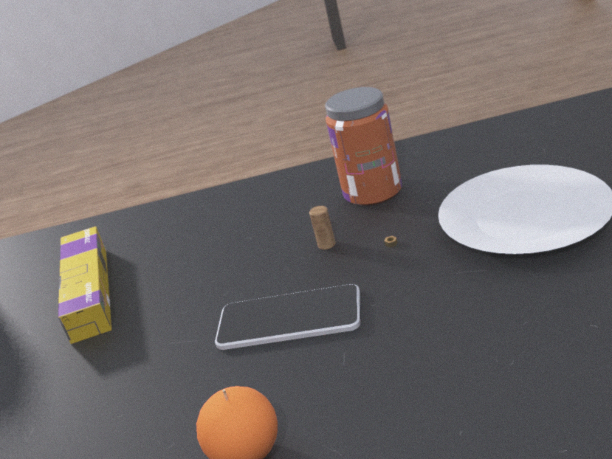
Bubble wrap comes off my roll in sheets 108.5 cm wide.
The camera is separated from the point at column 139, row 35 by 428 cm.
